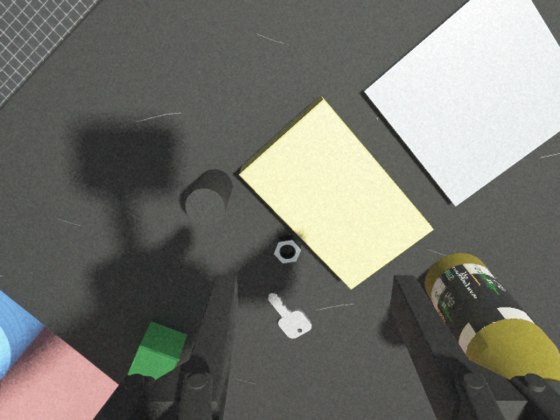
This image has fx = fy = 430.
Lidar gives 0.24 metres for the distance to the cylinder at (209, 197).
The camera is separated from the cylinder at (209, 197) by 0.24 metres.
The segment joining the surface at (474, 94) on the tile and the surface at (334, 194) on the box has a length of 0.099 metres.
